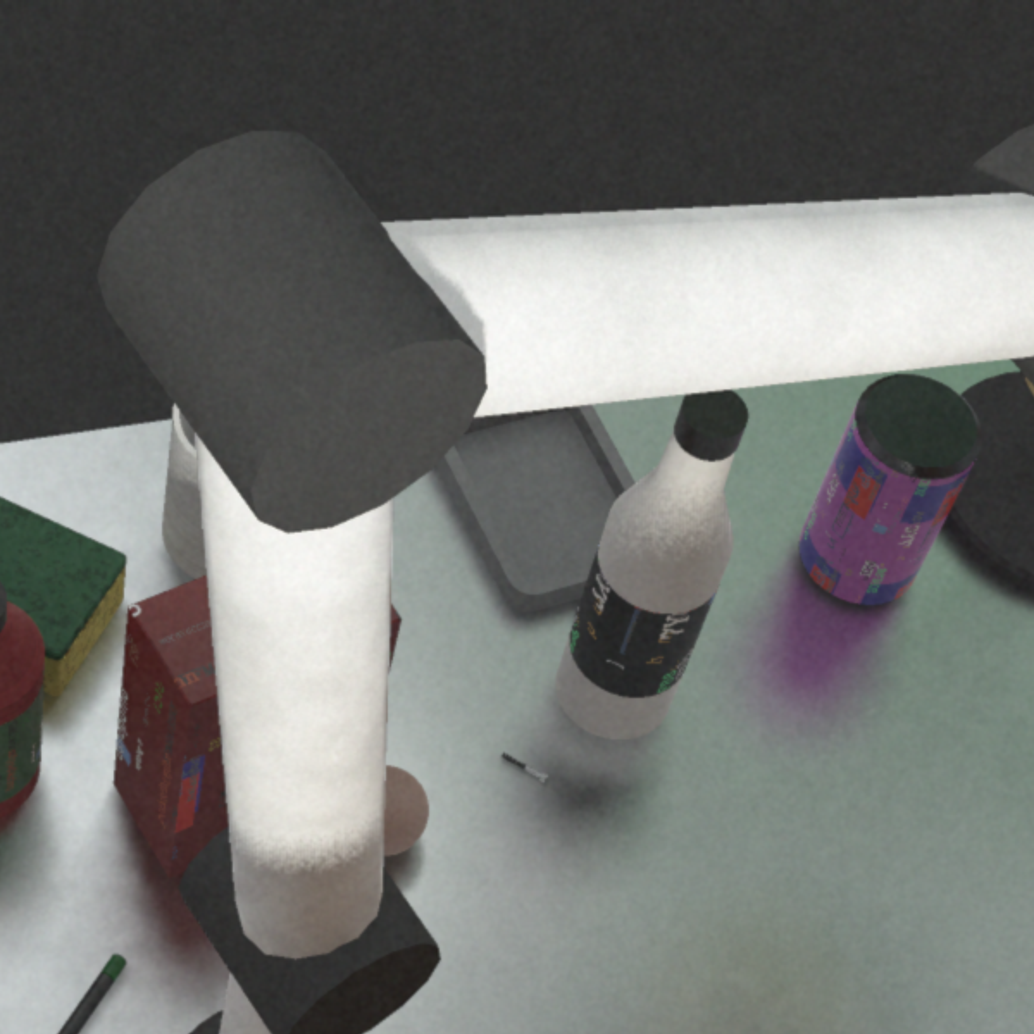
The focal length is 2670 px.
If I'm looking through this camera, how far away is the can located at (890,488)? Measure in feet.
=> about 4.4ft
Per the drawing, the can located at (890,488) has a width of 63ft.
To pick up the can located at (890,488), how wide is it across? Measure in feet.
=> It looks closer to 0.2ft, so I'd double-check that 63ft.
